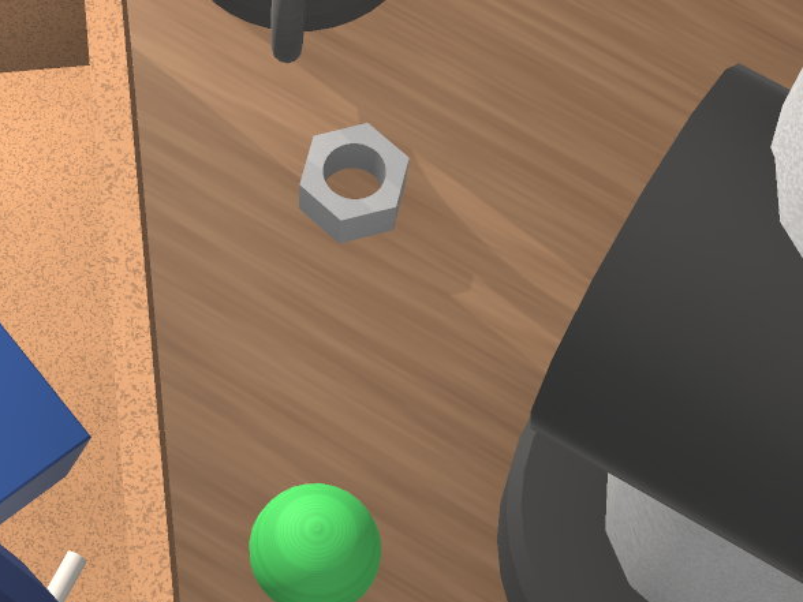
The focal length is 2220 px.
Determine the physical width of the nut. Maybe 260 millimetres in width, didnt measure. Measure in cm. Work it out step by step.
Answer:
Depth ~ 71.9 cm
Edge pixels: (303, 169), (402, 195)
Apparent span = sqrt((402 - 303)**2 + (195 - 169)**2) = 102 px
Real span = depth * apparent span / focal length = 71.9 * 102 / 2220 = 3.3 cm
